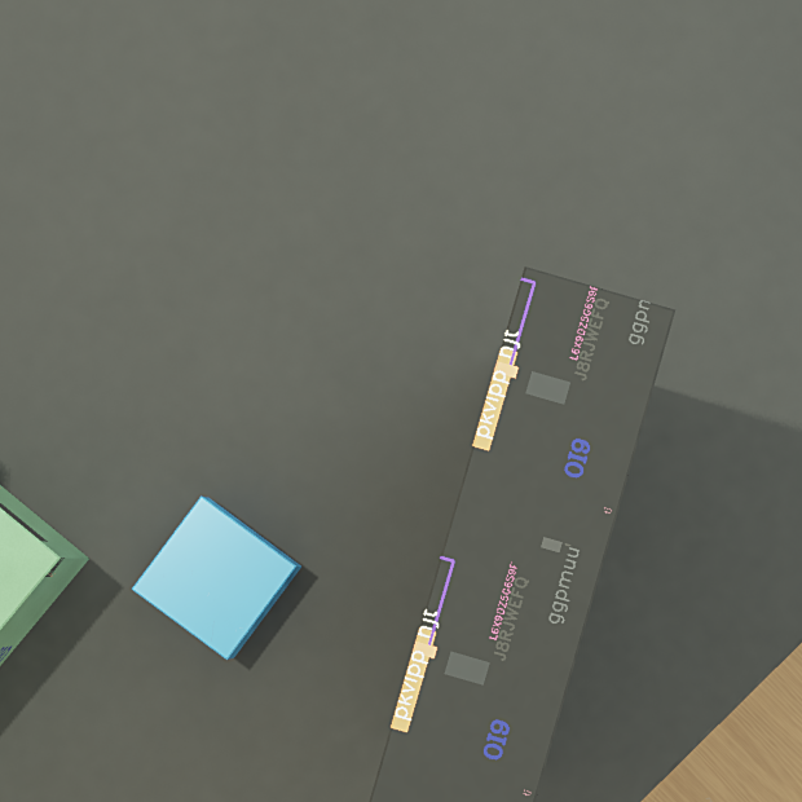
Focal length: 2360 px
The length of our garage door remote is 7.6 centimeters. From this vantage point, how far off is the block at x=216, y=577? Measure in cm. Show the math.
True size ≈ 5.4 cm
Endpoints: (167, 541), (265, 613)
Size in pixels = √((265 − 167)² + (613 − 541)²) = 122 px
Depth = focal length × true size / size in pixels = 2360 × 5.4 / 122 = 104.5 cm
